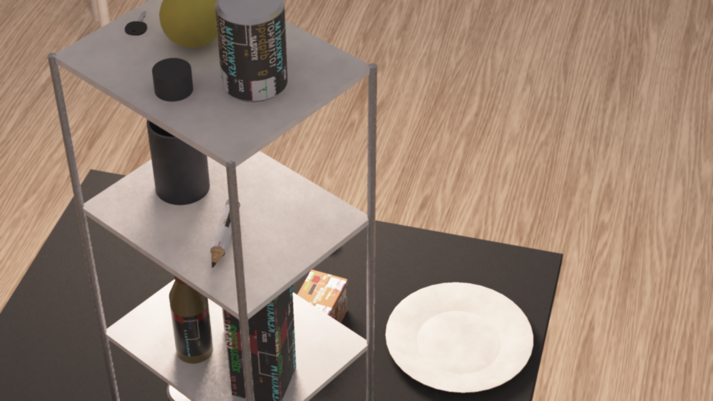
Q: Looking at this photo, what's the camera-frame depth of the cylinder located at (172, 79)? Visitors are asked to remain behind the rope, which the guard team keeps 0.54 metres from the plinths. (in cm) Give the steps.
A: Physical size ≈ 4.2 cm
Edges: (153, 81), (191, 77)
Size in pixels = √((191 − 153)² + (81 − 77)²) = 38 px
Focal length ≈ 1360 px
Depth = focal length × physical size / size in pixels = 1360 × 4.2 / 38 = 150.3 cm
